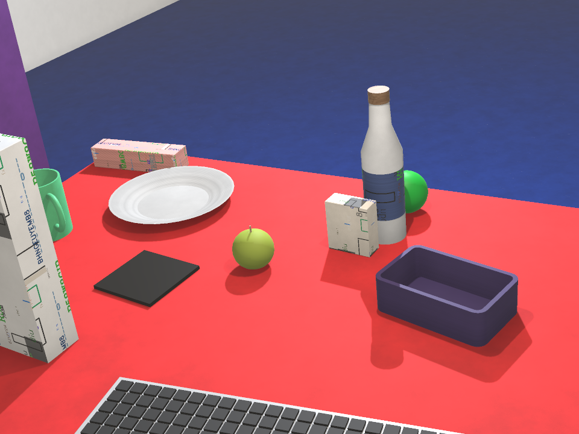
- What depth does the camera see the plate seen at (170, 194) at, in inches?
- 58.5 inches.
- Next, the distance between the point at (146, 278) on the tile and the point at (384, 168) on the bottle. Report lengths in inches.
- 14.8 inches.
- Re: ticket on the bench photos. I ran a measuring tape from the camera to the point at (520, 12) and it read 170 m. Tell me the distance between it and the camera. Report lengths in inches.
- 170 m can't be right. It looks like about 173.2 inches.
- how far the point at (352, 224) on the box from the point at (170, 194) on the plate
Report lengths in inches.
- 15.3 inches.
